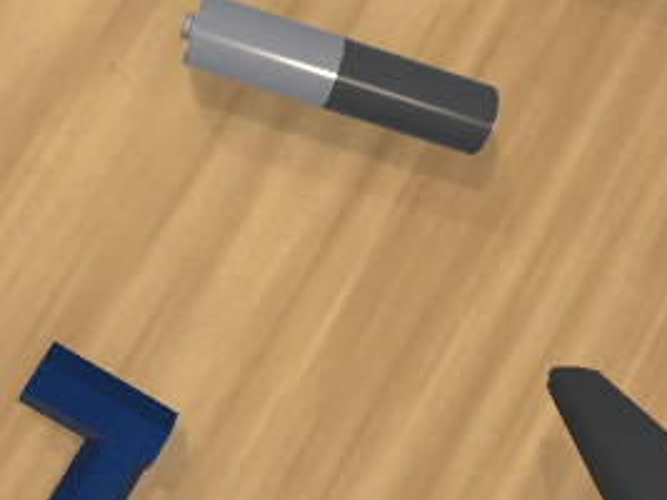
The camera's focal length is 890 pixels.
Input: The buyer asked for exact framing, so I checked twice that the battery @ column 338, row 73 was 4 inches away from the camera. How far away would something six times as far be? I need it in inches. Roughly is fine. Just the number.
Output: 24
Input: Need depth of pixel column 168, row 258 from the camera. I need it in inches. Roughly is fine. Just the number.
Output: 4
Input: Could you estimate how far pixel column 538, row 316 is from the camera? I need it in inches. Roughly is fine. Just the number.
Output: 5
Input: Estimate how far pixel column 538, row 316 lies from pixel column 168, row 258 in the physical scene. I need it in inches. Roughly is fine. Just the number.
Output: 2
